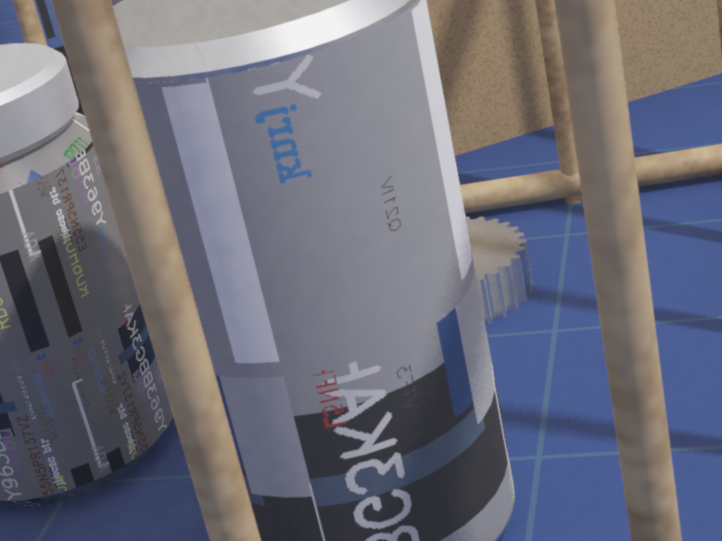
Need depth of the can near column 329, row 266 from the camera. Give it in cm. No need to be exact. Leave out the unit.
25
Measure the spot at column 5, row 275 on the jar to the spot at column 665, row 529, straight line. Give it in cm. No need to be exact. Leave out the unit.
19
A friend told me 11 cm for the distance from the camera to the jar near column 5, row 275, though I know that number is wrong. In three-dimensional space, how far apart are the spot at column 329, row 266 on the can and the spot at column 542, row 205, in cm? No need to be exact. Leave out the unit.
21
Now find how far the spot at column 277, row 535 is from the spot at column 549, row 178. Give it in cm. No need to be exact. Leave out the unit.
20
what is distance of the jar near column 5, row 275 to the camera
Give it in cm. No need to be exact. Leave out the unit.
31
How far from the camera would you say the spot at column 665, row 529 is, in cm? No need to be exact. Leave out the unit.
17
